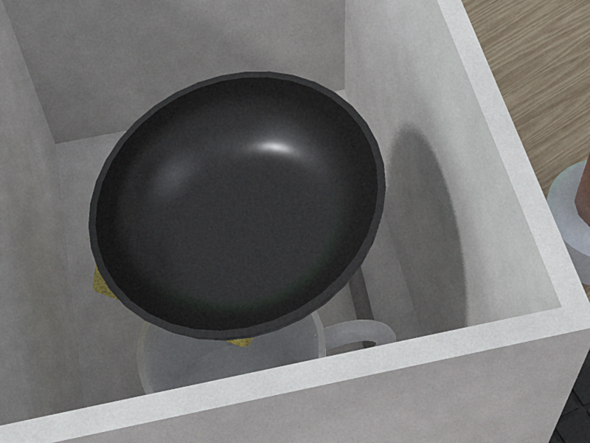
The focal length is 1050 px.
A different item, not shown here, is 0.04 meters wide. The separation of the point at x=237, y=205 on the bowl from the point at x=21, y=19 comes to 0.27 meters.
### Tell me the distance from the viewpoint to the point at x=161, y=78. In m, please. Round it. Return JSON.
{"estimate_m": 0.85}

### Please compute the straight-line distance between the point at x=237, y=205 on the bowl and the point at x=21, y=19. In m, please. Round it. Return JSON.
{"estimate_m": 0.27}

